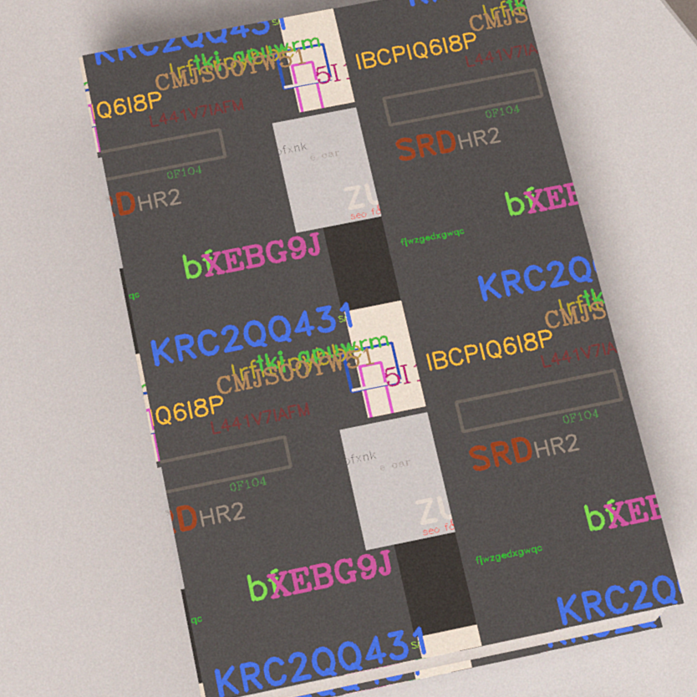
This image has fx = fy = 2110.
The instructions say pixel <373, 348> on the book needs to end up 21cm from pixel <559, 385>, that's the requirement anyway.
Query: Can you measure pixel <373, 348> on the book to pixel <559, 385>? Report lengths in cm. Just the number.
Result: 4.8
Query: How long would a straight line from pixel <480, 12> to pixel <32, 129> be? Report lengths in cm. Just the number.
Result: 12.8
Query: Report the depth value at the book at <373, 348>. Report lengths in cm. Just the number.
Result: 52.9
